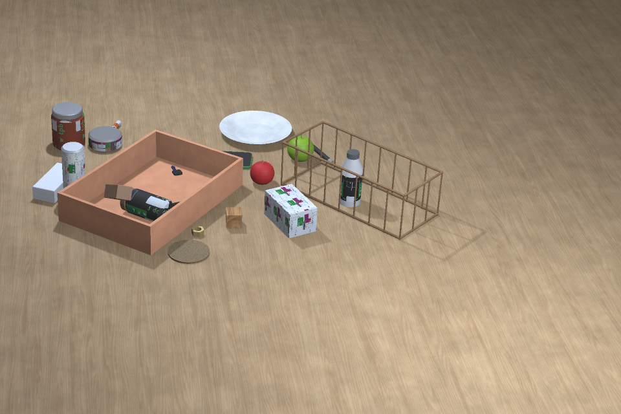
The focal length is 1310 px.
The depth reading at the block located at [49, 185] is 3.1 m.
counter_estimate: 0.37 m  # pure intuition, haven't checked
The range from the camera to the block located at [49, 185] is 3.1 m.
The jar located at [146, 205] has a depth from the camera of 3.01 m.
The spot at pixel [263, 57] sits 3.85 m from the camera.
